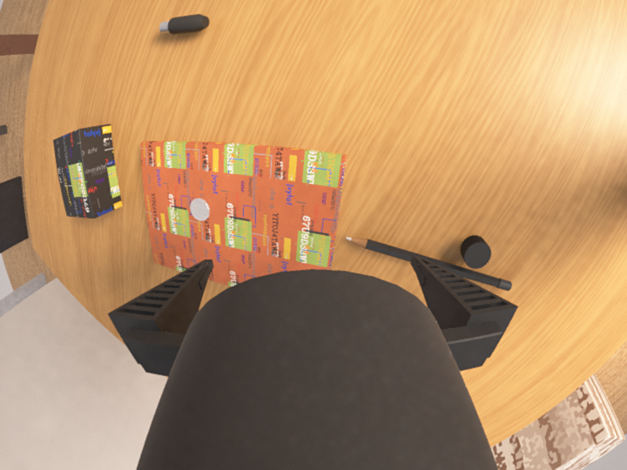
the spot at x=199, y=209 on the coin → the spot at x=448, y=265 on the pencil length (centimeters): 21
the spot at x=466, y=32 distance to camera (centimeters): 13
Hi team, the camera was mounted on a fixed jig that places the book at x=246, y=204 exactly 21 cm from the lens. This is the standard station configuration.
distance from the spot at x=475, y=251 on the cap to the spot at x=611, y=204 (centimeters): 16
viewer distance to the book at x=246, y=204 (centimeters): 21
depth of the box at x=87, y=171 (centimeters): 20
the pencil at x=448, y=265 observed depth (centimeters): 19
